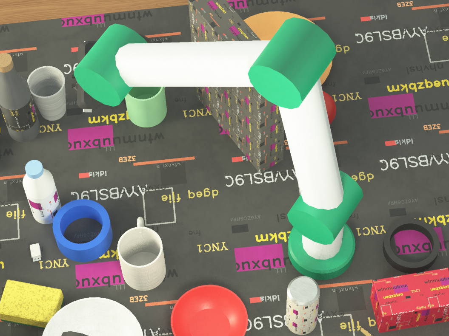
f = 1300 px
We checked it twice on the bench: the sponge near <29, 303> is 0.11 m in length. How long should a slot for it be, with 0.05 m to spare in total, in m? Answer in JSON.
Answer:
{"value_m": 0.16}
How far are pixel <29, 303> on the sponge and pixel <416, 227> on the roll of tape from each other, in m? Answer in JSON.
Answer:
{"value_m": 0.74}
